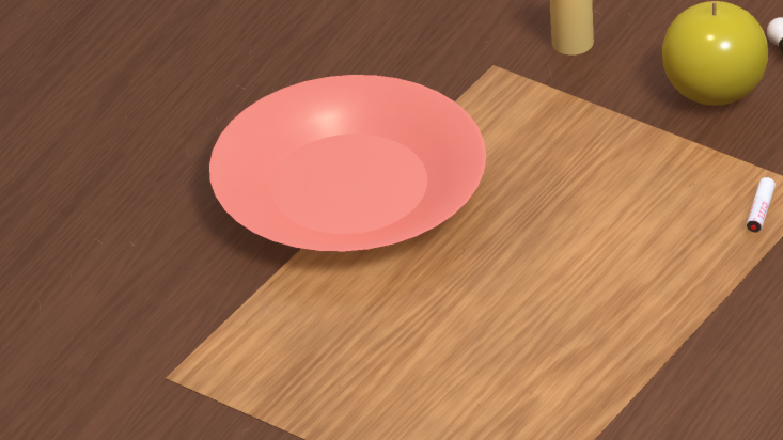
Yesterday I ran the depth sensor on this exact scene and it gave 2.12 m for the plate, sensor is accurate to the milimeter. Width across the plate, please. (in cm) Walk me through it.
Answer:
Distance from the camera ≈ 212.0 cm (your figure)
Opposite edges: (209, 162), (484, 162)
Span in pixels = 484 − 209 = 275 px
Focal length ≈ 4540 px
Physical span = distance from the camera × span in pixels ÷ focal length = 212.0 × 275 ÷ 4540 = 12.8 cm
